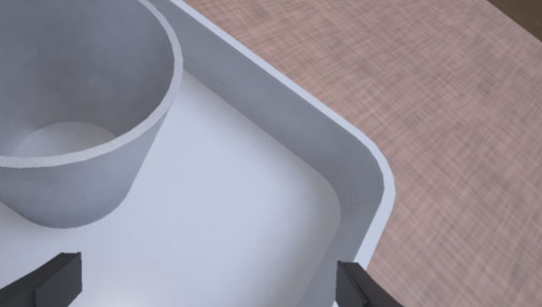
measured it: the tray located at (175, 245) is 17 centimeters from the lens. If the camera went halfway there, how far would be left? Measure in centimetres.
8.5

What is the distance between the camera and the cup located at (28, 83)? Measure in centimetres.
14.9

